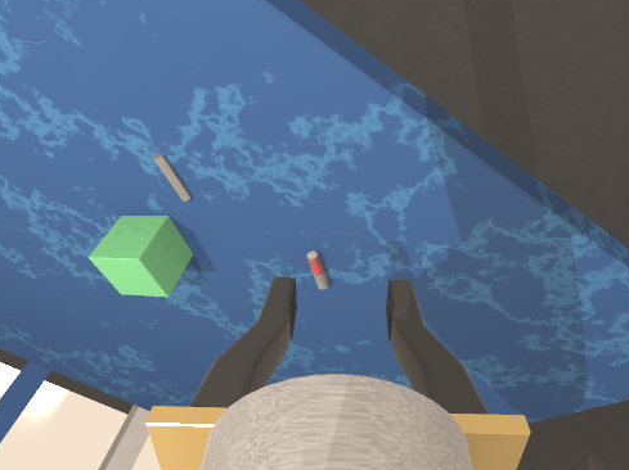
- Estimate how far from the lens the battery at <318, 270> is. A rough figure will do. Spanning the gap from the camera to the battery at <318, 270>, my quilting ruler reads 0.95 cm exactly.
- Roughly 40 cm. The 0.95 cm figure must have the wrong number or unit.
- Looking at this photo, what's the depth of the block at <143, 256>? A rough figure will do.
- Approx. 39 cm.
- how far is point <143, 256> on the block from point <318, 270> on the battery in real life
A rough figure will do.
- Approx. 15 cm.
